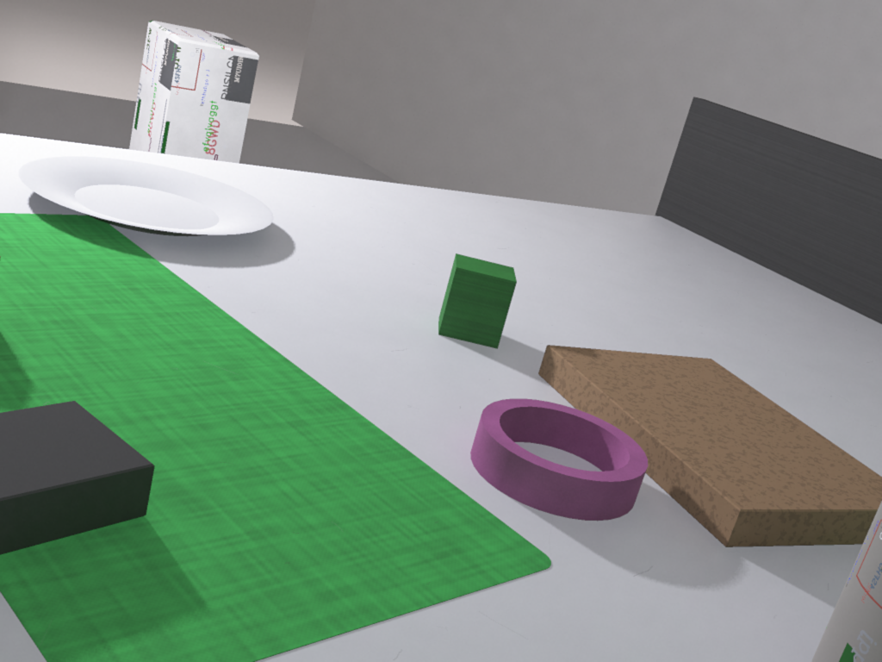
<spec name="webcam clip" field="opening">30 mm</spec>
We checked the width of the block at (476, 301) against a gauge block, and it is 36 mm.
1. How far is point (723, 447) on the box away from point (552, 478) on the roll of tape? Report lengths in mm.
About 110 mm
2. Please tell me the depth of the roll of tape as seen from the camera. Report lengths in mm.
About 415 mm
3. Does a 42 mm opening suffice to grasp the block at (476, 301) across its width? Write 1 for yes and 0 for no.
1
